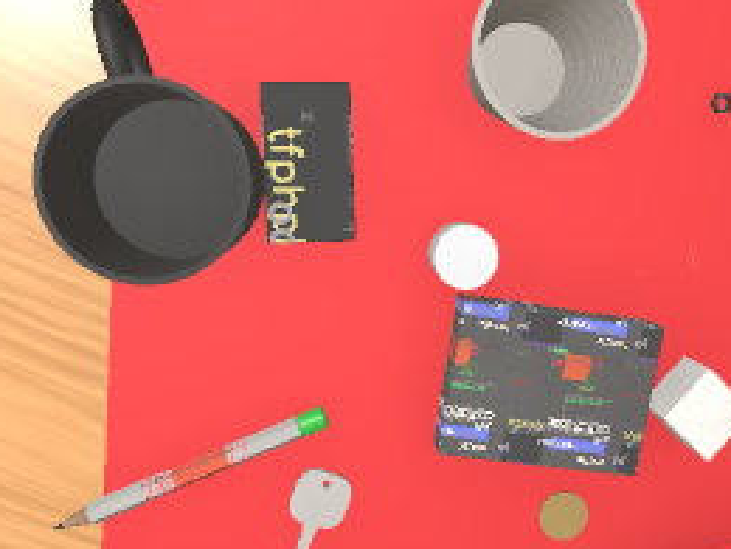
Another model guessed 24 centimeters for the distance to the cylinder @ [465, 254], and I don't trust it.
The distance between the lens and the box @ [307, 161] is 39 centimeters.
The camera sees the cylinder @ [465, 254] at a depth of 41.2 centimeters.
